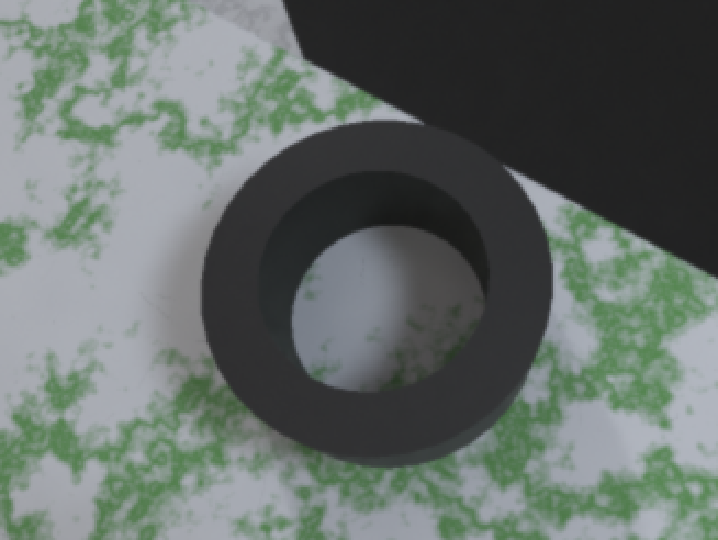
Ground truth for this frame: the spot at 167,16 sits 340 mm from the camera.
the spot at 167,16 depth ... 340 mm
